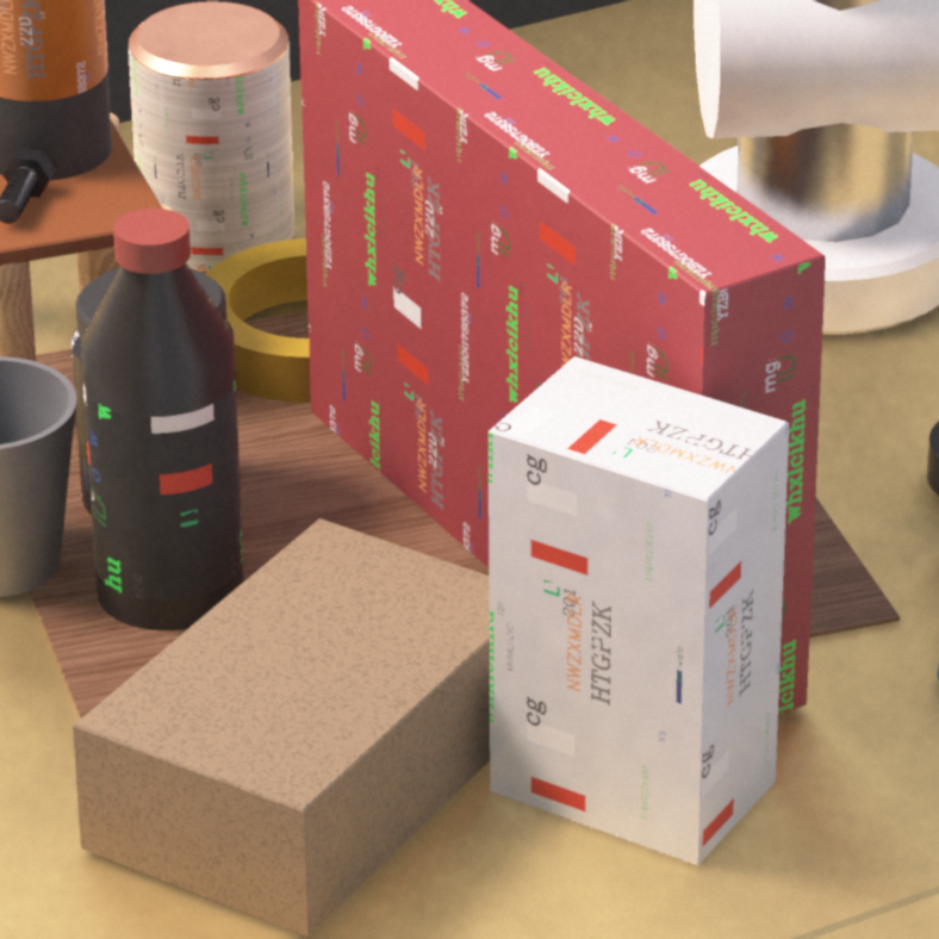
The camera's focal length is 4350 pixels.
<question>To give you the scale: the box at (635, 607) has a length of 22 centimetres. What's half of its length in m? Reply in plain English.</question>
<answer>Going by the figure you gave, it's 0.11 meters.</answer>
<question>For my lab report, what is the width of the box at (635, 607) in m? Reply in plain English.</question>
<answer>In reality, the box at (635, 607) is 0.14 meters wide.</answer>
